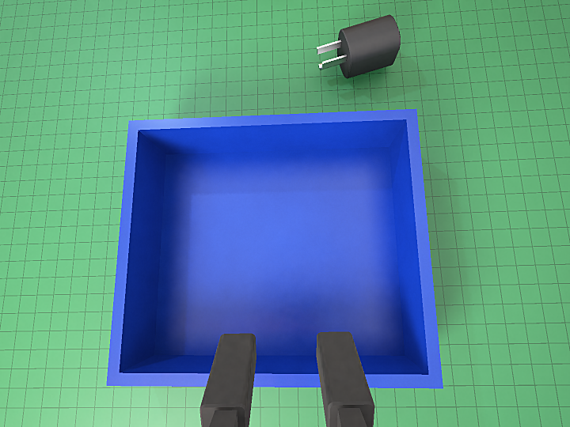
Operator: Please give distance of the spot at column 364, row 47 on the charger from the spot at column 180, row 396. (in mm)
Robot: About 274 mm
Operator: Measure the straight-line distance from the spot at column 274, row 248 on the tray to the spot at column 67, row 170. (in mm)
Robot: About 178 mm
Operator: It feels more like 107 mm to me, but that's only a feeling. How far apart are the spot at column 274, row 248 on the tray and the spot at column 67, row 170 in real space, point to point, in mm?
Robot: About 178 mm
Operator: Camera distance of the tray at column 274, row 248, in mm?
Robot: About 240 mm
